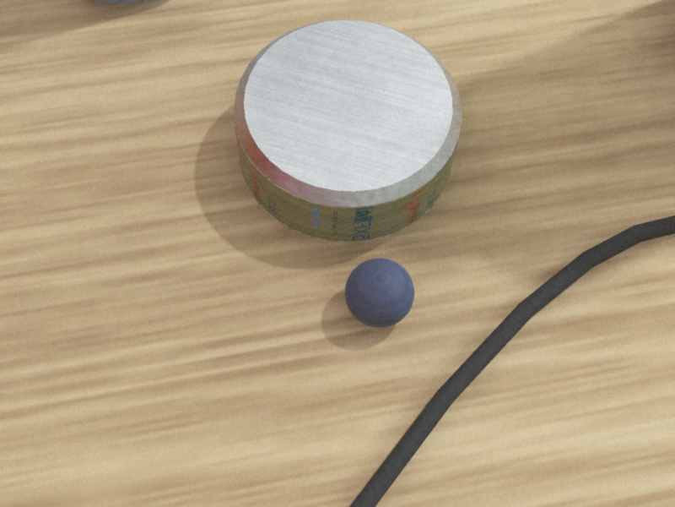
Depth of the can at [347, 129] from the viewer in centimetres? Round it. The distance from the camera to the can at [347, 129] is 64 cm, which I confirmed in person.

64 cm

